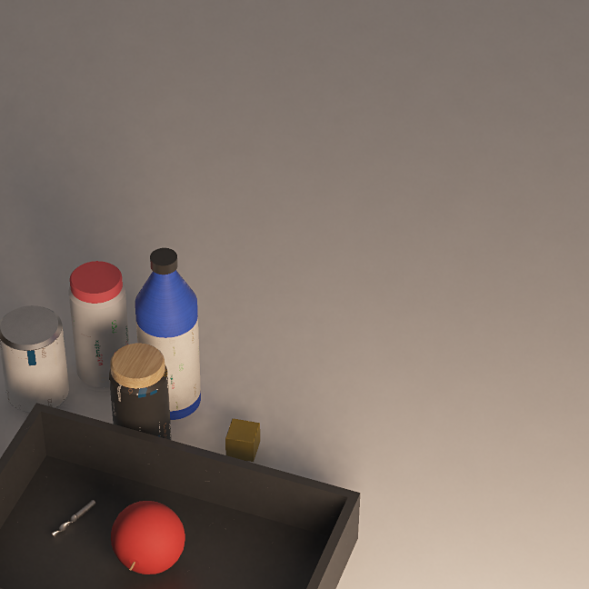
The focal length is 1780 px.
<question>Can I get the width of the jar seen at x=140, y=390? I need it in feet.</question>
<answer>0.2 ft</answer>
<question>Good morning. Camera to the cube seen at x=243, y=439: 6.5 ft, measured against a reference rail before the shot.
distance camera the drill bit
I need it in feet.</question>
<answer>6.4 ft</answer>
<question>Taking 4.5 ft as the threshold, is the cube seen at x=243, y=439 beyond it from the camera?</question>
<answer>yep</answer>
